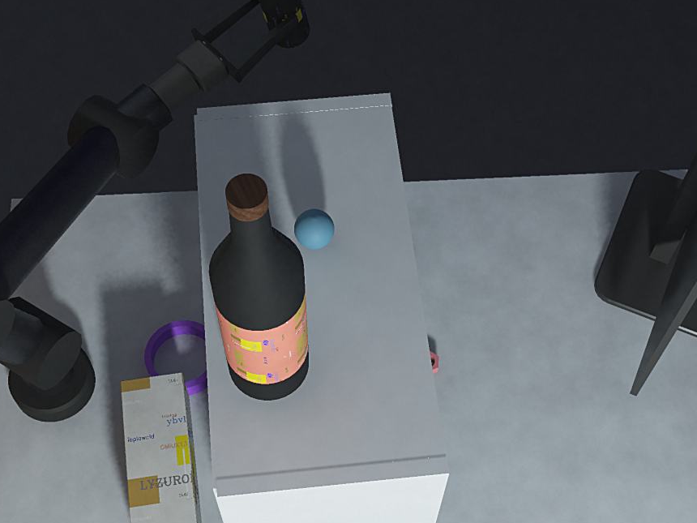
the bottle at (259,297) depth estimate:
0.87m
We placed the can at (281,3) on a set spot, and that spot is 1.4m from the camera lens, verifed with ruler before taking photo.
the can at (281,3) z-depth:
1.4m
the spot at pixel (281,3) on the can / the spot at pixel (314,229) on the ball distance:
0.42m
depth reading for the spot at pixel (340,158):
1.18m
